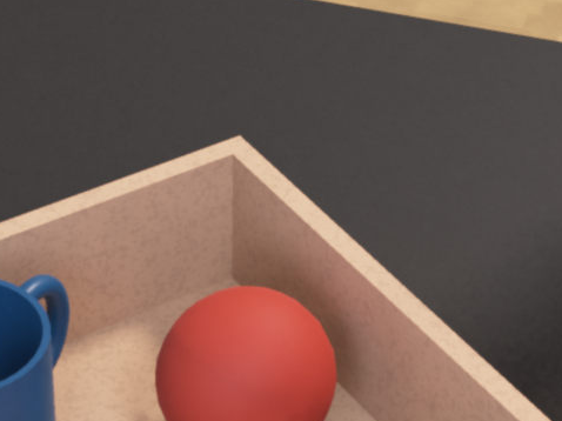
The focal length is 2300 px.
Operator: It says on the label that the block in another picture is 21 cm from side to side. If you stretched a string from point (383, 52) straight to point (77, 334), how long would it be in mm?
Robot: 287 mm
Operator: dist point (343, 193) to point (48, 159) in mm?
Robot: 151 mm
